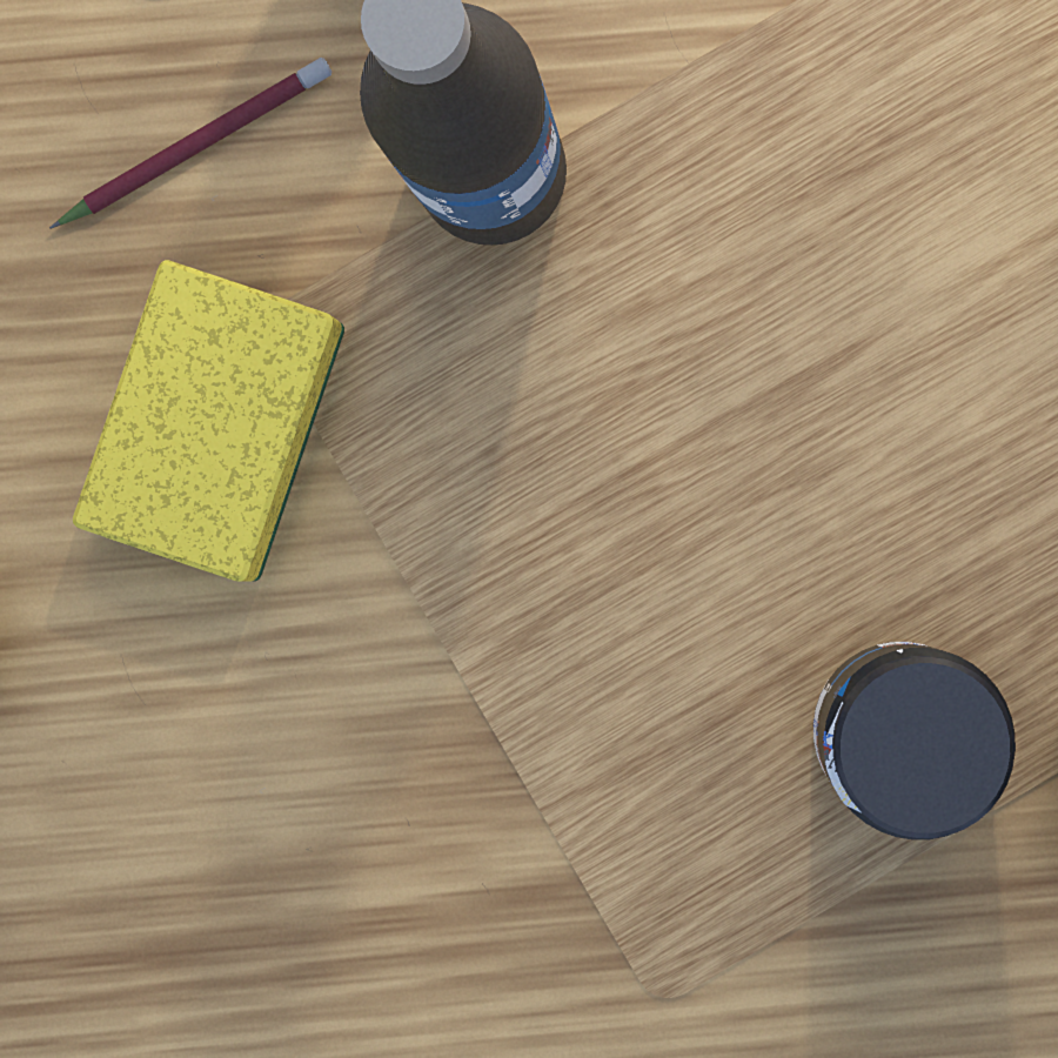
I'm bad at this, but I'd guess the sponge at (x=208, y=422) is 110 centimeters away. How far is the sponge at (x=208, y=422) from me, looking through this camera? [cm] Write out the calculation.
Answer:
Actual size: about 7.3 cm
Edge pixels: (116, 391), (302, 454)
Size in the image = sqrt((302 - 116)^2 + (454 - 391)^2) = 196 px
Focal length: about 2180 px
Distance = focal length * actual size / size in the image = 2180 * 7.3 / 196 = 81.2 cm
